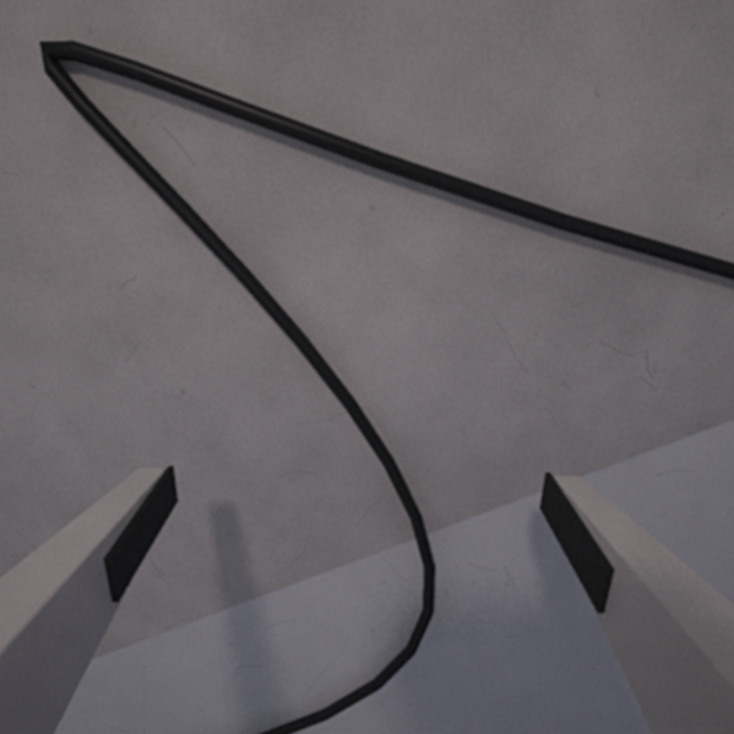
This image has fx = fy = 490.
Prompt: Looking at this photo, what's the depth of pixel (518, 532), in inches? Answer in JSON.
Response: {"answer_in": 6.8}

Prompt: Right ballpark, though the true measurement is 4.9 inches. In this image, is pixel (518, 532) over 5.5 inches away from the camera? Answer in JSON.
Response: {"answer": false}

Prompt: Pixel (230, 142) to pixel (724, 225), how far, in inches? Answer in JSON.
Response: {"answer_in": 3.7}

